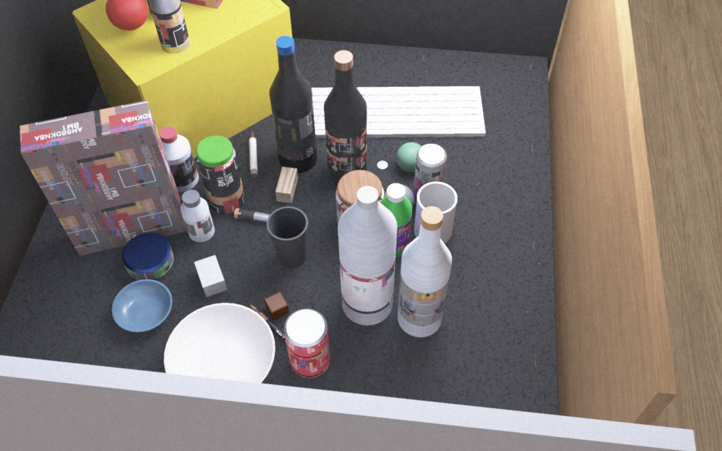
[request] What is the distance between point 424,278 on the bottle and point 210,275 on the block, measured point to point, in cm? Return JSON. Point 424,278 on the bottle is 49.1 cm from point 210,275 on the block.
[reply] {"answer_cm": 49.1}
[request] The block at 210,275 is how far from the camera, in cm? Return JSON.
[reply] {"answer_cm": 162.1}
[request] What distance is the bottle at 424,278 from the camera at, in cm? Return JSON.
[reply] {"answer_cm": 139.2}
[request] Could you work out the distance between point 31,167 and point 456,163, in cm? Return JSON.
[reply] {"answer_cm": 94.3}
